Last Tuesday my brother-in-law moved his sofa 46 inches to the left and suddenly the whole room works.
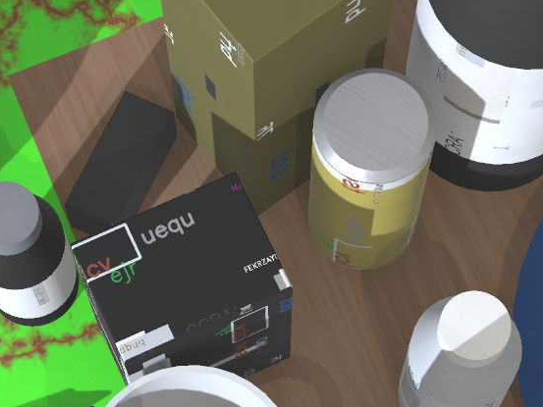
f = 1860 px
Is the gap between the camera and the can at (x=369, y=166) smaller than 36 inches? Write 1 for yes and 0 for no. 1
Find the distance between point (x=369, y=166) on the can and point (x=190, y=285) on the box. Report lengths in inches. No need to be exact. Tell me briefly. Somewhere around 4 inches.
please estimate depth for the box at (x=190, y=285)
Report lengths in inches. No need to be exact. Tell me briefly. The box at (x=190, y=285) sits about 31 inches away.
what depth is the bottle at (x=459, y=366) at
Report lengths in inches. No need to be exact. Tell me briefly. The camera is 31 inches from the bottle at (x=459, y=366).
